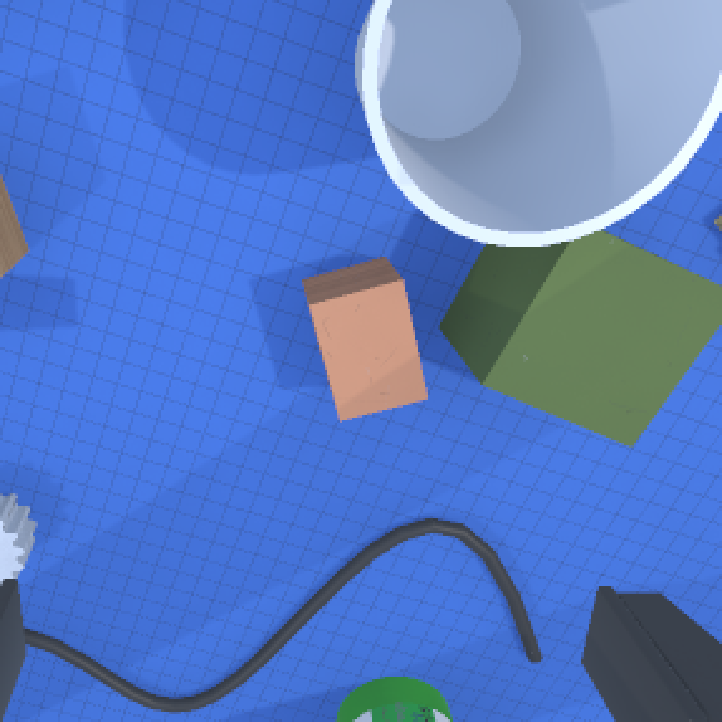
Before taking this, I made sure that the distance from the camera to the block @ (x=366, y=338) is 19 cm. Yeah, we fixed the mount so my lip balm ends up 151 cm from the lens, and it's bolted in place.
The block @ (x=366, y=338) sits 19 cm from the camera.
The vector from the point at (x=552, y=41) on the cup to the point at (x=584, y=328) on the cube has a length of 6 cm.
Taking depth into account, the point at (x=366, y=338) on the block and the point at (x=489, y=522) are 9 cm apart.
